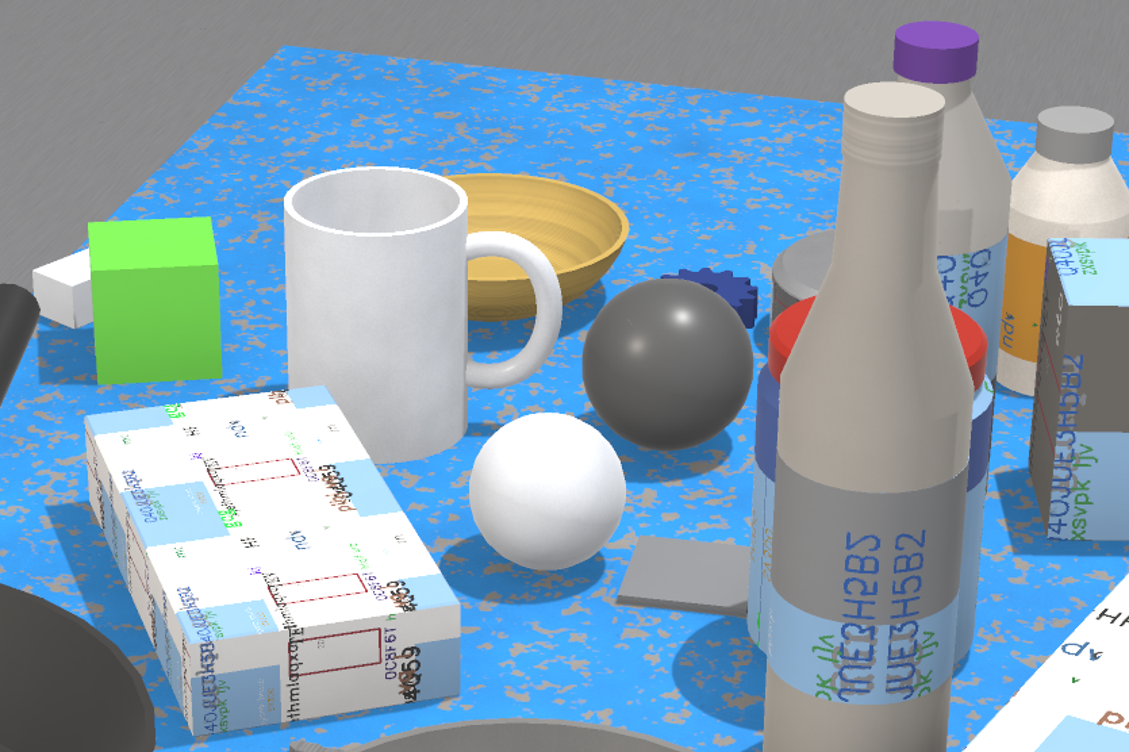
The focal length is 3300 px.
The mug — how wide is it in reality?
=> approx. 4.2 inches
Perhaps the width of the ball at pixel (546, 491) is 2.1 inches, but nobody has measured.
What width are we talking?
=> approx. 2.2 inches
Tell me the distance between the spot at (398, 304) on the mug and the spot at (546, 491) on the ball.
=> approx. 4.7 inches
